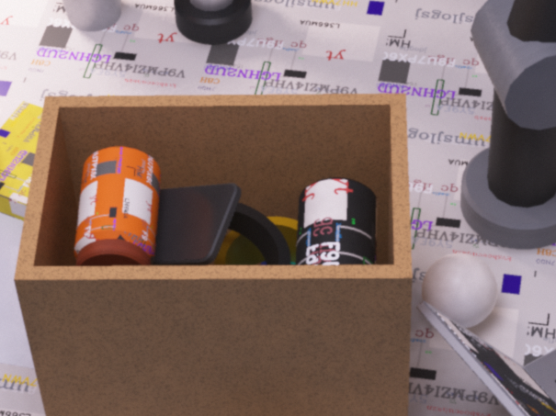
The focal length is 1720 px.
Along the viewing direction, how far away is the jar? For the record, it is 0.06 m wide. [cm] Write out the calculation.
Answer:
Physical size: about 6.0 cm (given)
Edges: (79, 204), (157, 210)
Apparent size = sqrt((157 - 79)^2 + (210 - 204)^2) = 78 px
Depth = focal length * physical size / apparent size = 1720 * 6.0 / 78 = 132.3 cm
